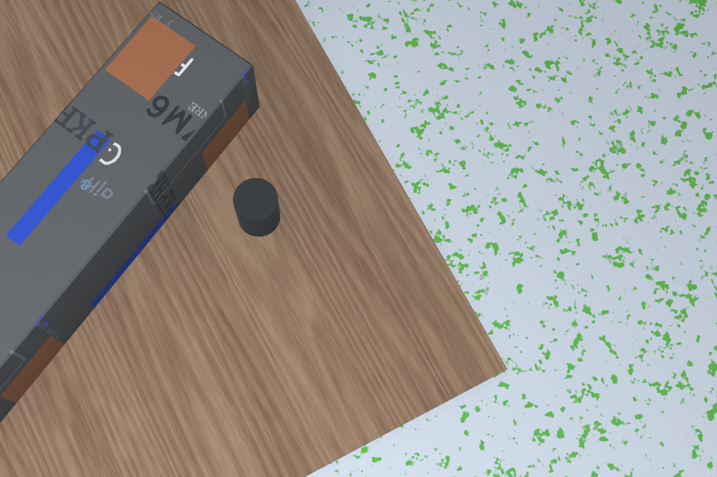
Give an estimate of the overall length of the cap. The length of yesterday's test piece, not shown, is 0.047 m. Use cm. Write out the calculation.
Distance ≈ 36.3 cm
Endpoints: (250, 178), (264, 235)
Size in the image = √((264 - 250)² + (235 - 178)²) = 59 px
Focal length ≈ 970 px
Actual size = distance × size in the image / focal length = 36.3 × 59 / 970 = 2.2 cm
